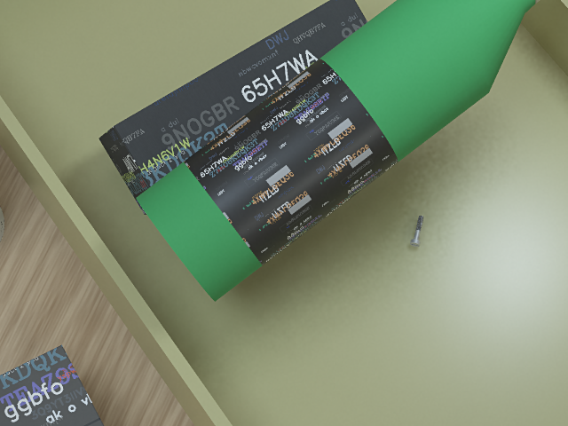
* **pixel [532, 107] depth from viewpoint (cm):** 123.9
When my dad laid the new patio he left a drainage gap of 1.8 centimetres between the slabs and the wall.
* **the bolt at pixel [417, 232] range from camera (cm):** 118.6
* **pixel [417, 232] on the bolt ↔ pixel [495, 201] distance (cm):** 6.6
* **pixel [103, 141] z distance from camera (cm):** 118.1
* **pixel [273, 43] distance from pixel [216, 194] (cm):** 15.4
